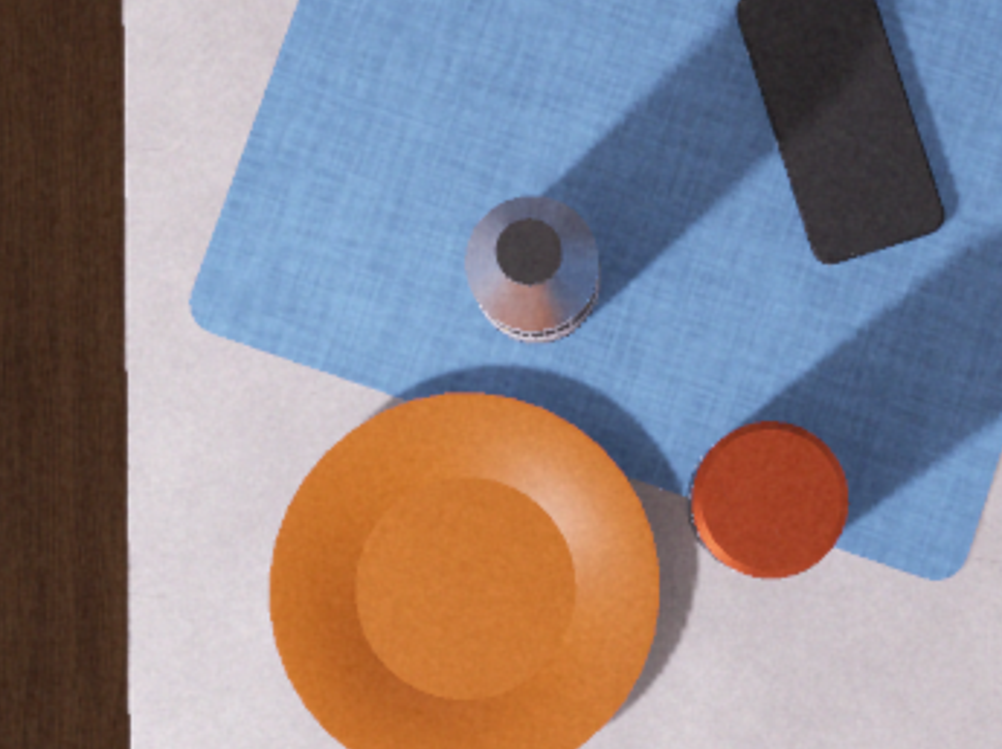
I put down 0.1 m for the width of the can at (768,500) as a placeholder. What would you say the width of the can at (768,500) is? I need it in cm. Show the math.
Distance ≈ 130.1 cm
Opposite edges: (686, 499), (846, 499)
Span in the image = 846 - 686 = 160 px
Focal length ≈ 2770 px
True span = distance × span in the image / focal length = 130.1 × 160 / 2770 = 7.5 cm
